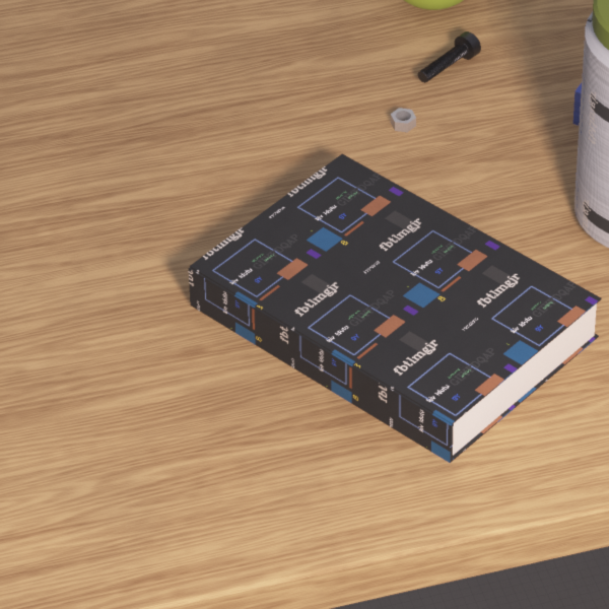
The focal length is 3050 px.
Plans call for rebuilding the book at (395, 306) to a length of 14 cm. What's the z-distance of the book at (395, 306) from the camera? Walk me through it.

Physical size ≈ 18.2 cm
Endpoints: (256, 217), (537, 387)
Size in pixels = √((537 - 256)² + (387 - 217)²) = 328 px
Distance = focal length · physical size / size in pixels = 3050 · 18.2 / 328 = 169.2 cm
